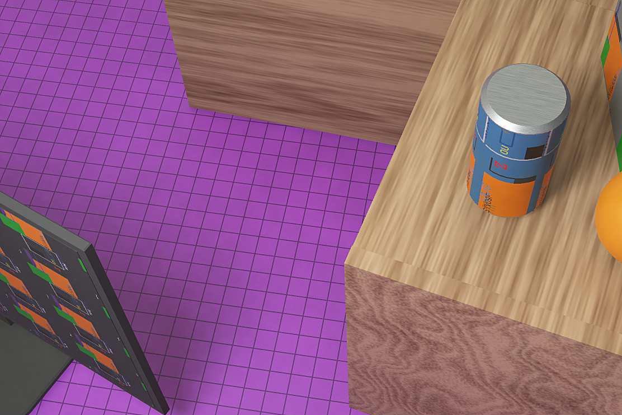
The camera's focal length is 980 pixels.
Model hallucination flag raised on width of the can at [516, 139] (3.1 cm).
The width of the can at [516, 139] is 6.3 cm.
